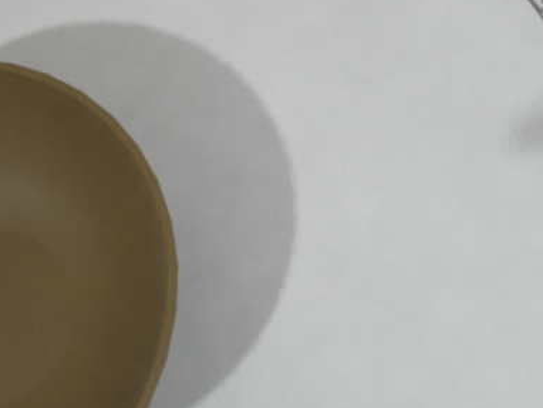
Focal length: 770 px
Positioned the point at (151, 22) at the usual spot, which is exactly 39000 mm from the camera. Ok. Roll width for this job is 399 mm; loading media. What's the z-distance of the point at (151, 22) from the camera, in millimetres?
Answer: Roughly 317 mm. The 39000 mm figure must have the wrong number or unit.
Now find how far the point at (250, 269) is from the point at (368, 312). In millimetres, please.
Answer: My estimate is 45 mm.
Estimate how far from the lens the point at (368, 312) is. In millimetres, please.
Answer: 277 mm or so.
